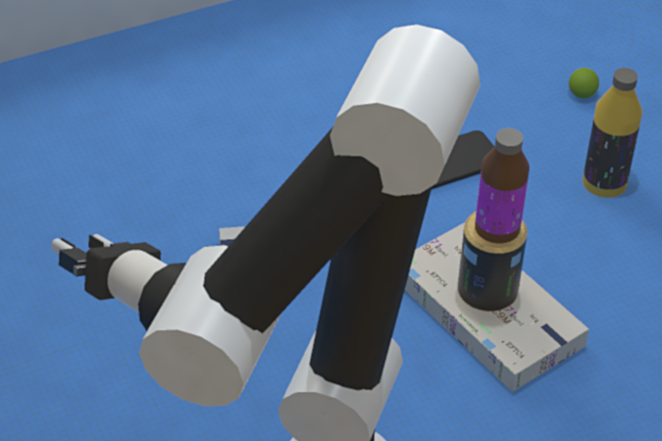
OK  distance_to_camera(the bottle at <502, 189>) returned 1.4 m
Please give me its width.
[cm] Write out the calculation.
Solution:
Distance from the camera = 140.0 cm (your figure)
Edge pixels: (480, 182), (526, 188)
Size in the image = sqrt((526 - 480)^2 + (188 - 182)^2) = 46 px
Focal length: about 1570 px
True size = distance from the camera * size in the image / focal length = 140.0 * 46 / 1570 = 4.1 cm
